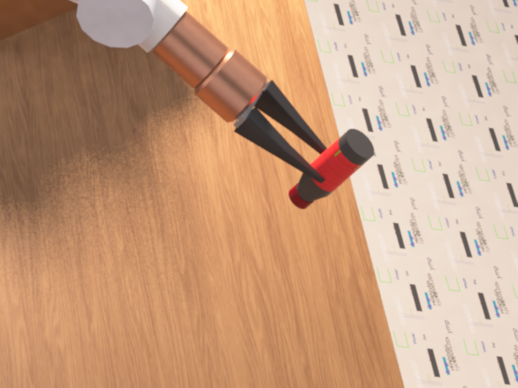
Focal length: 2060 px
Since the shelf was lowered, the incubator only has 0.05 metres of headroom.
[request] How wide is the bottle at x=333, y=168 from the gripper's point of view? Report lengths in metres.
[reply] Roughly 0.04 metres
